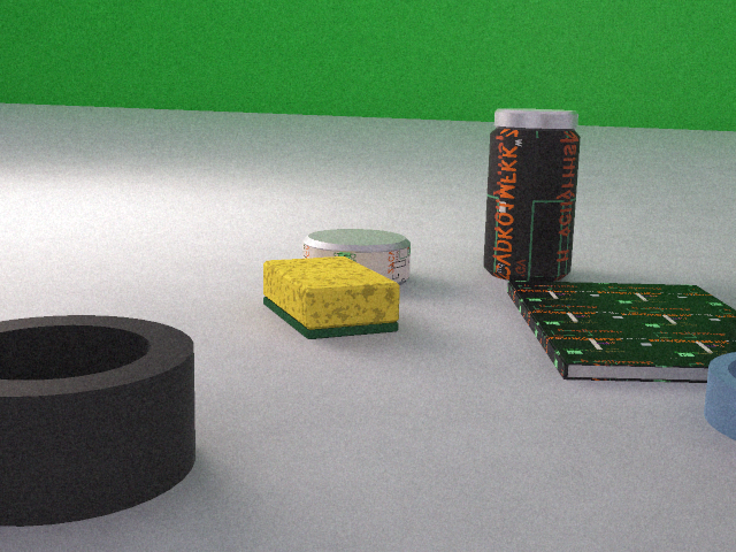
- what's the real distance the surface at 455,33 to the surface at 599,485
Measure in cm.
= 346.2
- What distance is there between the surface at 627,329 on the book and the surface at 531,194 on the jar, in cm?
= 18.3
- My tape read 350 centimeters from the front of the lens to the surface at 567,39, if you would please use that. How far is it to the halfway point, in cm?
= 175
